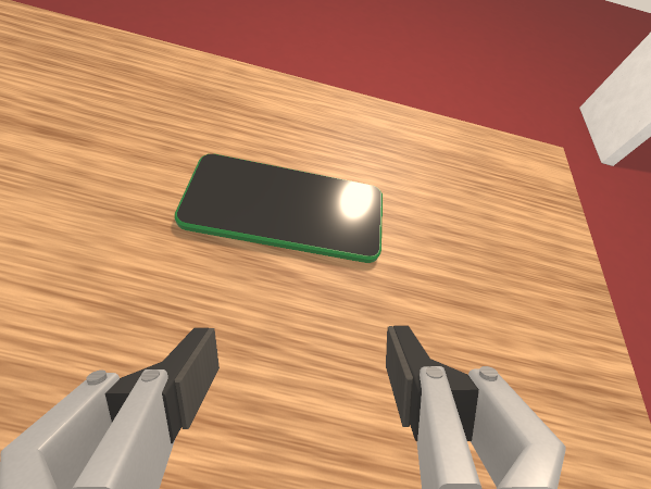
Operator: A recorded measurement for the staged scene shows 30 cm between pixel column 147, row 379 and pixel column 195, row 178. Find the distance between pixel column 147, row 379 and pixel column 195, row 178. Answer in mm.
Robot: 300
